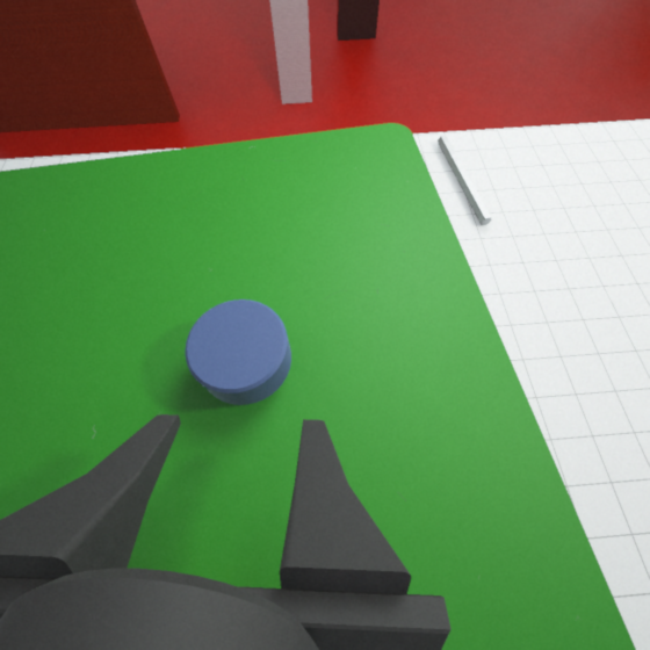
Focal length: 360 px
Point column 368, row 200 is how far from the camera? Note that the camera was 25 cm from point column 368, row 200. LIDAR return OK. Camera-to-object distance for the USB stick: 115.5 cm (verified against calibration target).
The range from the camera to point column 368, row 200 is 25 cm.
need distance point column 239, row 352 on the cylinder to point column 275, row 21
The distance from point column 239, row 352 on the cylinder to point column 275, row 21 is 158.7 cm.
